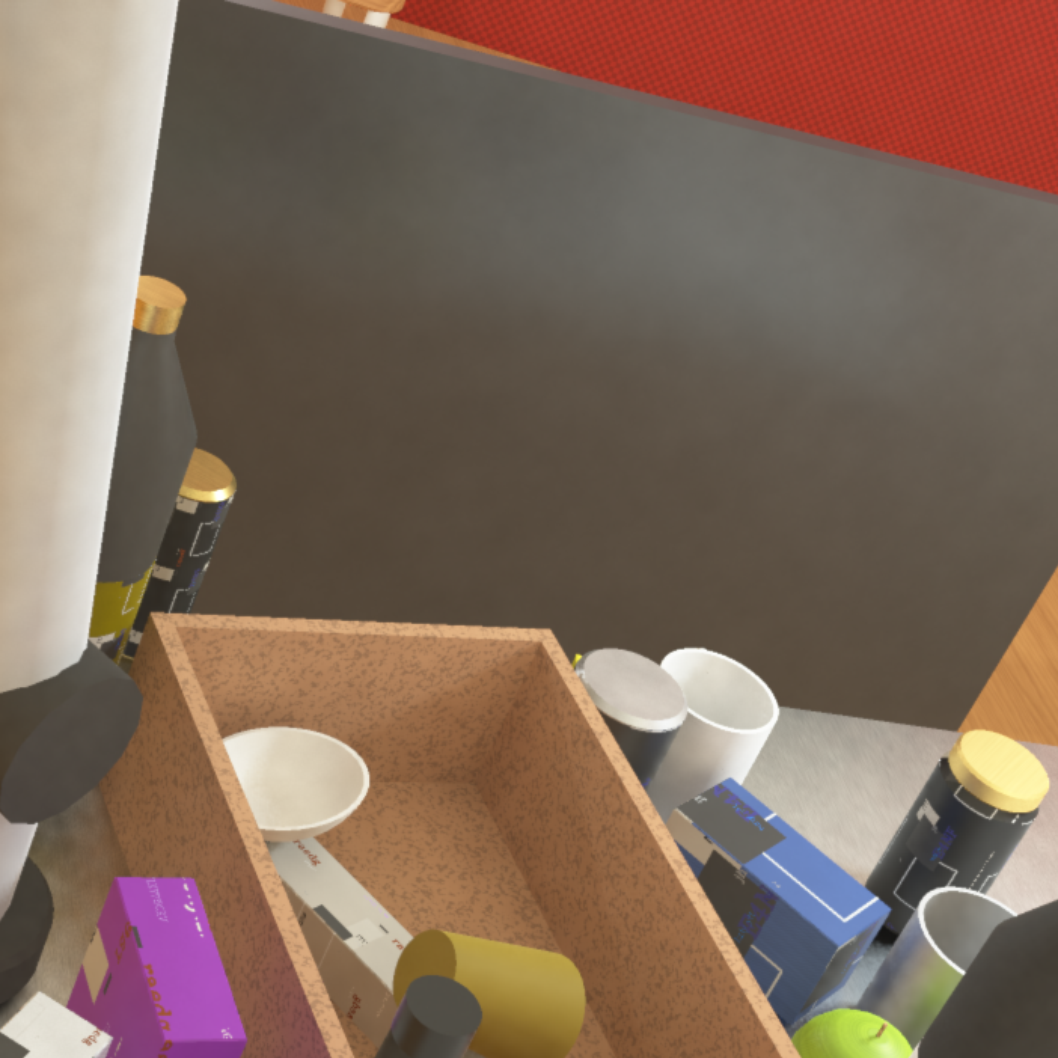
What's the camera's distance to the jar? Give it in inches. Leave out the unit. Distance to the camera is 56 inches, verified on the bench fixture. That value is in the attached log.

56

